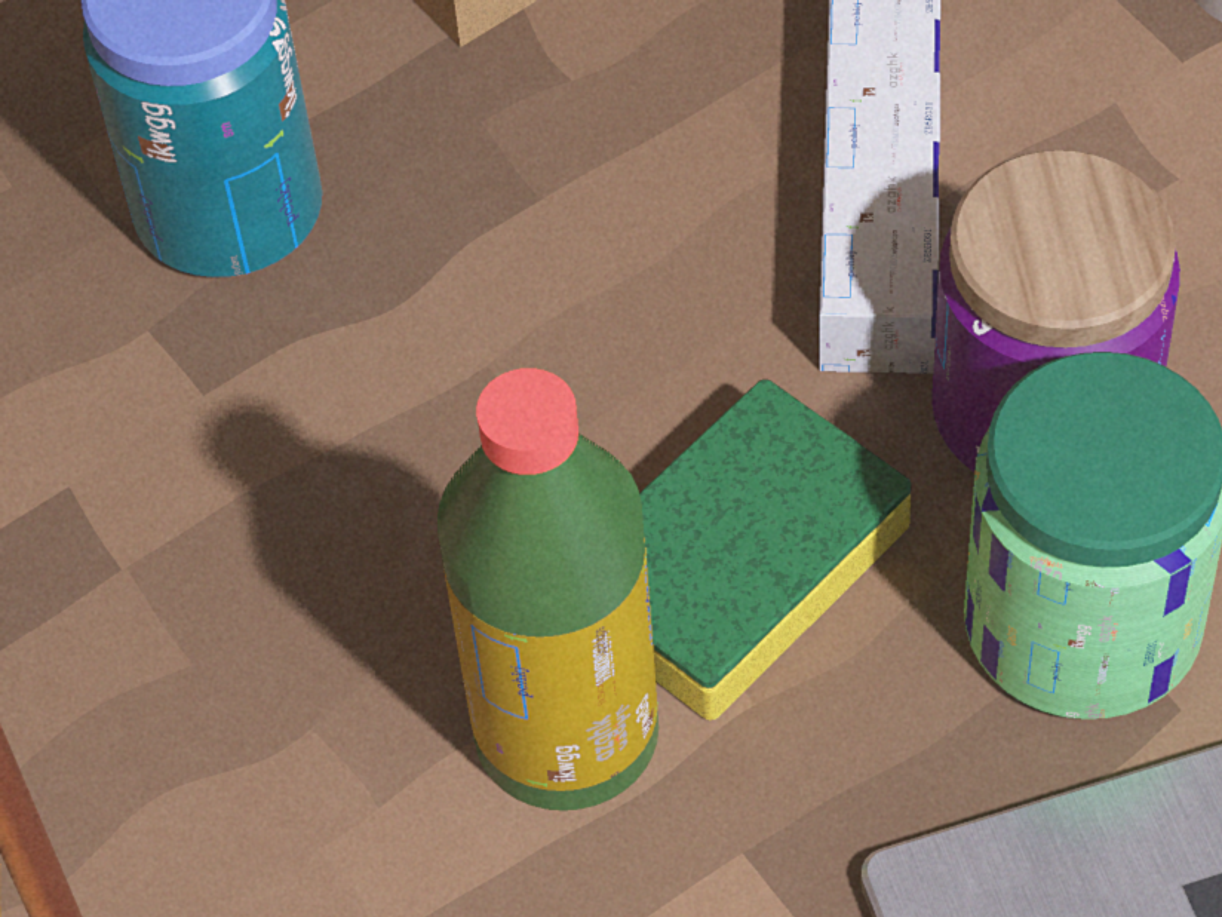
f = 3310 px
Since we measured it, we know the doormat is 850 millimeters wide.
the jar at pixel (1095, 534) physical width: 83 millimeters
